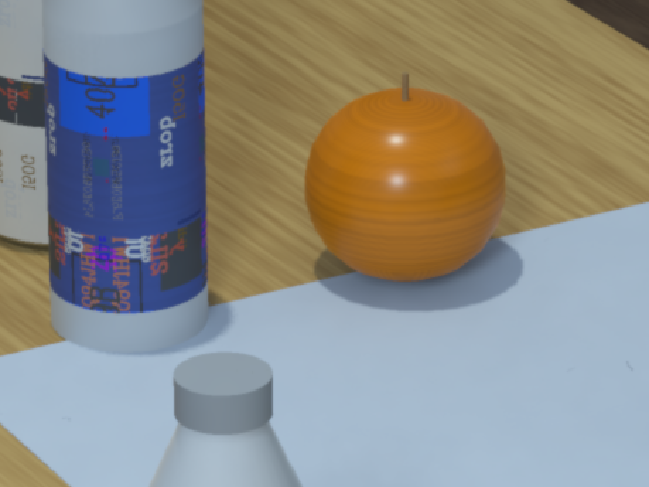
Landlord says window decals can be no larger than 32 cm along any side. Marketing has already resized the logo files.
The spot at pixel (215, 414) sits 214 cm from the camera.
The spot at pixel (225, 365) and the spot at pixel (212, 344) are 34 cm apart.
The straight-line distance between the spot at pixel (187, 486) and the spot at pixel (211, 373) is 3 cm.
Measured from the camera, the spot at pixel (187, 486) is 214 cm away.
